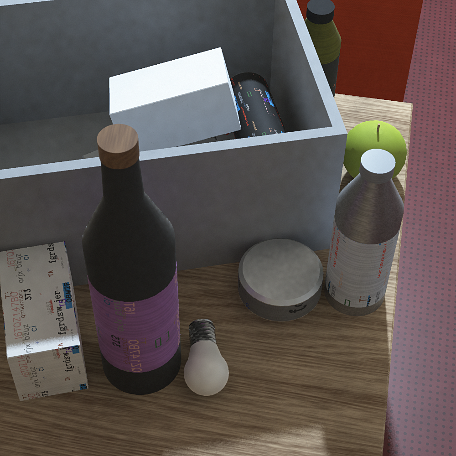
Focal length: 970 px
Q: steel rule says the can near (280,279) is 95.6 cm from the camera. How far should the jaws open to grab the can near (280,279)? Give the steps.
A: Distance = 95.6 cm (given)
Edge pixels: (238, 280), (322, 280)
Span in the image = 322 - 238 = 84 px
True span = distance · span in the image / focal length = 95.6 · 84 / 970 = 8.3 cm
